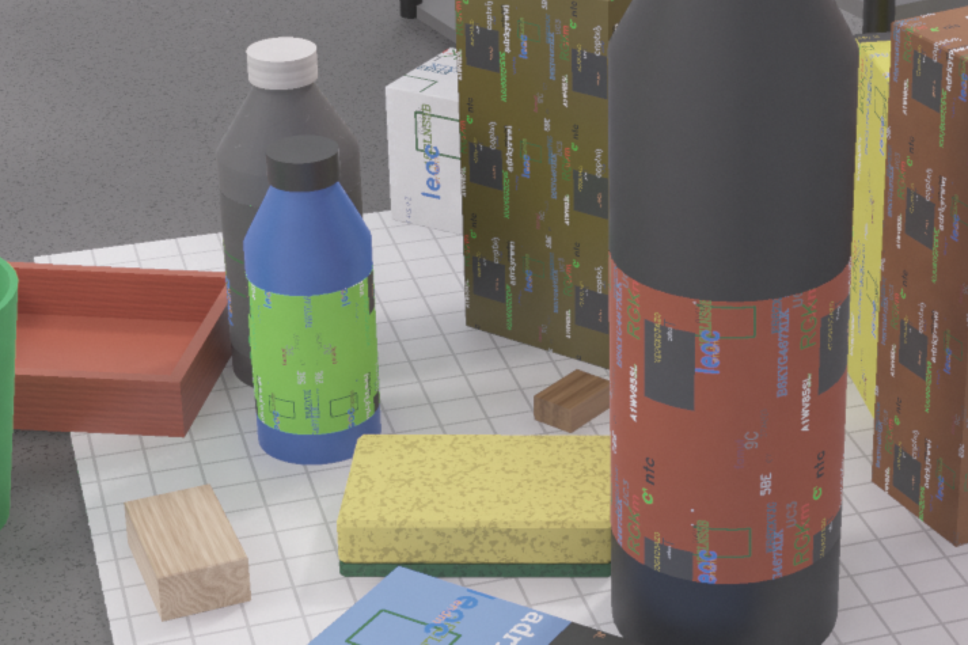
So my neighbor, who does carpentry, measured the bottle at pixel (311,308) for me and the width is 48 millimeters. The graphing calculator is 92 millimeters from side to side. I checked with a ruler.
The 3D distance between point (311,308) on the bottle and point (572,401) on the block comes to 119 millimeters.
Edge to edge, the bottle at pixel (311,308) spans 48 millimeters.
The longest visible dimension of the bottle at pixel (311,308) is 132 millimeters.
